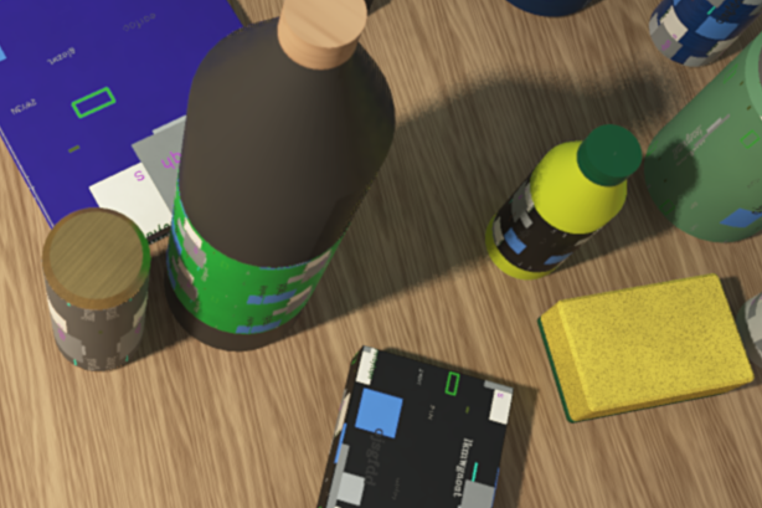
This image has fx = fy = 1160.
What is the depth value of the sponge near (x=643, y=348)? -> 672 millimetres
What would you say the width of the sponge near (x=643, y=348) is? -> 71 millimetres
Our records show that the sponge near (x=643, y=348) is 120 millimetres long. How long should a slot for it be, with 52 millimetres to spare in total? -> 172 millimetres
